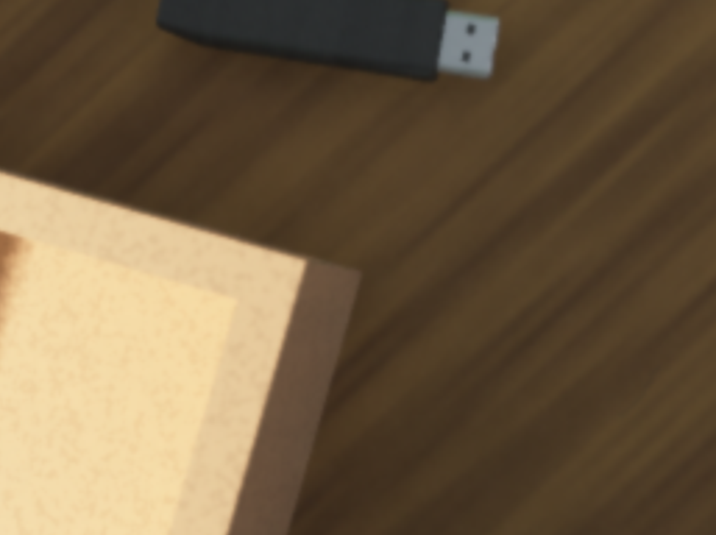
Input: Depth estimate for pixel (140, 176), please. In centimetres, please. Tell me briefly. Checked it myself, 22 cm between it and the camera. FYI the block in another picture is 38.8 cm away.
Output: Pixel (140, 176) is at a depth of 22 cm.
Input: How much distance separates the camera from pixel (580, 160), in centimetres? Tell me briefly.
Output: The z-distance from the camera to pixel (580, 160) is 20.8 cm.
